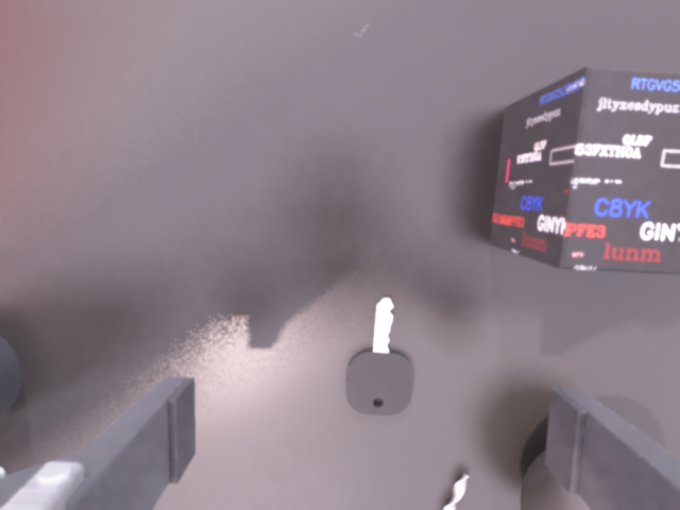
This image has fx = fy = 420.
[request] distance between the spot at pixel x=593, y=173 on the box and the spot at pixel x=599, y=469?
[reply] 7.1 cm.
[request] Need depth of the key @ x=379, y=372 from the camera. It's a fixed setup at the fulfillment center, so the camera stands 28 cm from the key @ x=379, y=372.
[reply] 28 cm.
